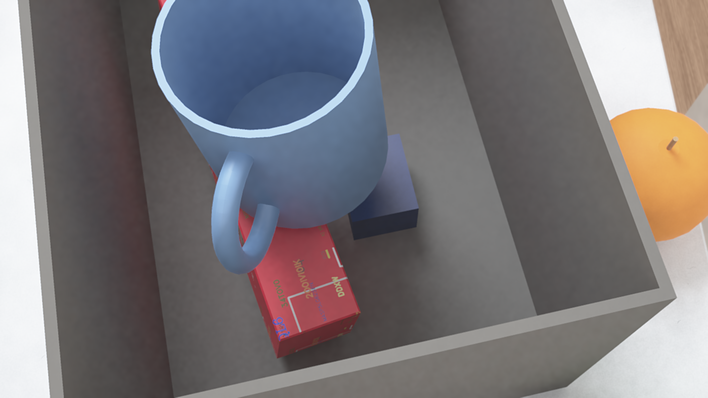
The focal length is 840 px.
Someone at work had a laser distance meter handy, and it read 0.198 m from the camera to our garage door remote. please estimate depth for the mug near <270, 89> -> 0.407 m
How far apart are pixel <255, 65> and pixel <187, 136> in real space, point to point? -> 0.105 m
